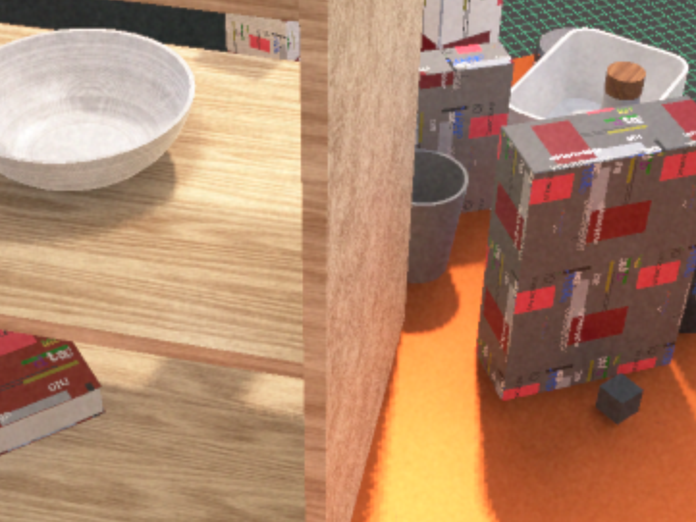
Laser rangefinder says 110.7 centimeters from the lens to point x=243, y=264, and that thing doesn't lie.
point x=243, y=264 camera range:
110.7 centimeters.
